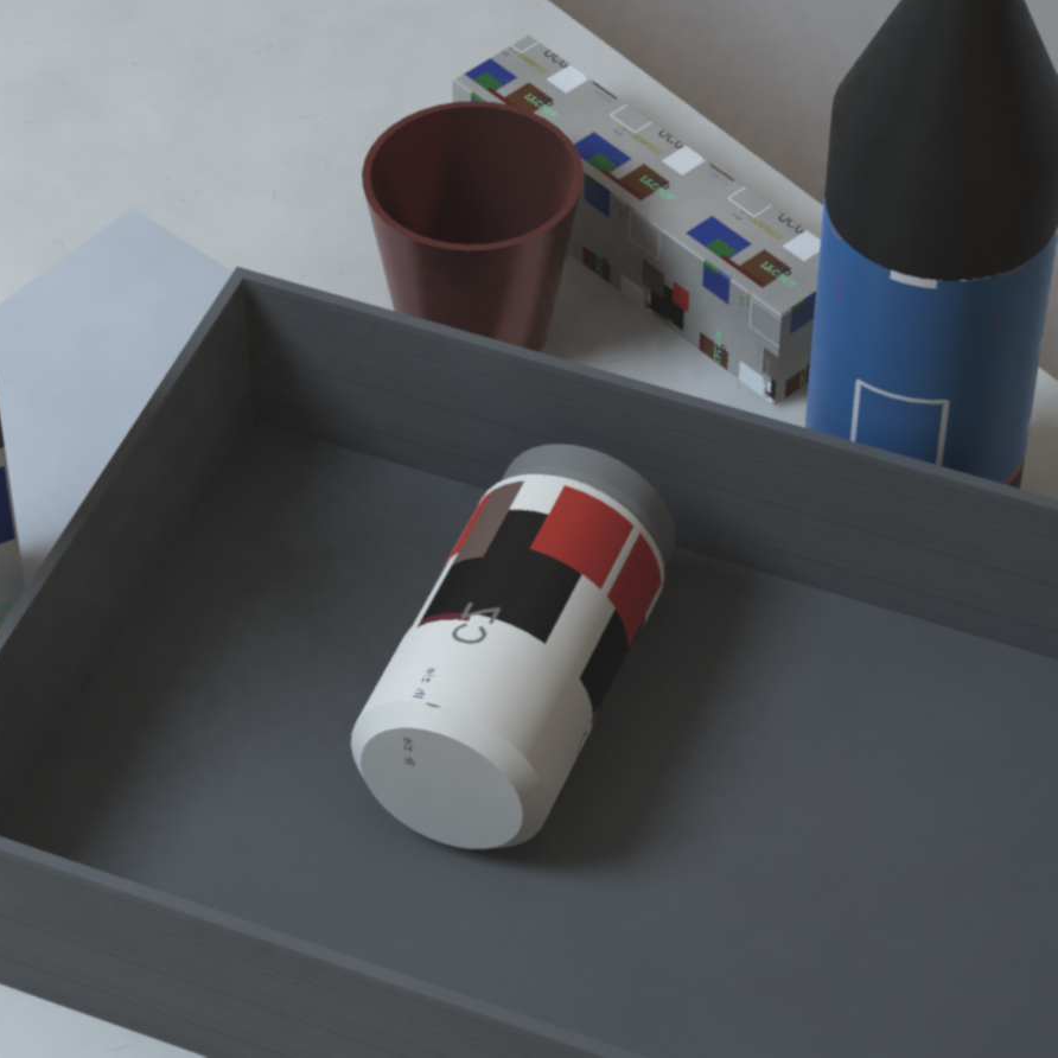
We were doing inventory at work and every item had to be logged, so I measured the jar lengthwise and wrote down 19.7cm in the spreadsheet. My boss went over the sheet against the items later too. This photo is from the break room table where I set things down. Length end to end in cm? 19.7cm.
